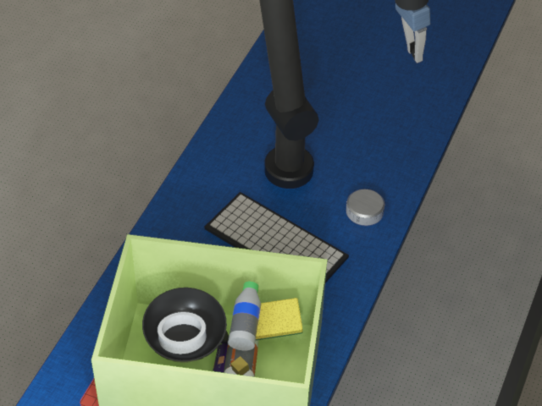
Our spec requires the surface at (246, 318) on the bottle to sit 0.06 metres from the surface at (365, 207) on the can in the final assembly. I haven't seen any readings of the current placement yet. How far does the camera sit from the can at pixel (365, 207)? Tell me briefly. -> About 2.73 metres from the camera.
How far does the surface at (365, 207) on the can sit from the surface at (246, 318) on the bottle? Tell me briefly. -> I'd say 0.53 metres.
